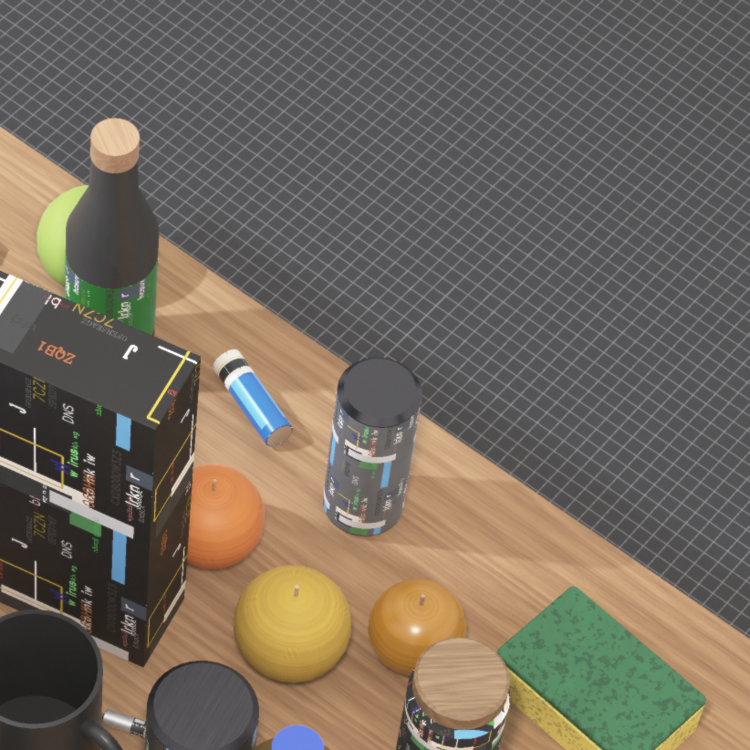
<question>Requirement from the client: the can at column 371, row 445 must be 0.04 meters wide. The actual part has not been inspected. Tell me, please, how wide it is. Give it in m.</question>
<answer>0.05 meters.</answer>
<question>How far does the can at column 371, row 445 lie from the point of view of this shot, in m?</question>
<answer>1.99 meters.</answer>
